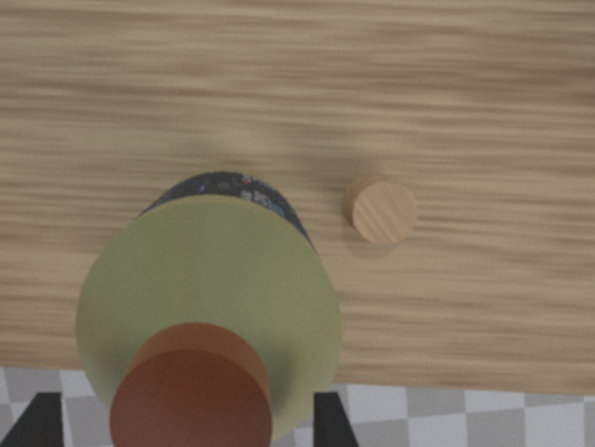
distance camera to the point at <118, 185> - 0.23 m
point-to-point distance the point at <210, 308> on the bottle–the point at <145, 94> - 0.14 m
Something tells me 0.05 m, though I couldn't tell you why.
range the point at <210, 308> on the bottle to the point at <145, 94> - 0.14 m
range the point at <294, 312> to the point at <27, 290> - 0.16 m
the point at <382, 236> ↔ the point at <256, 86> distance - 0.08 m
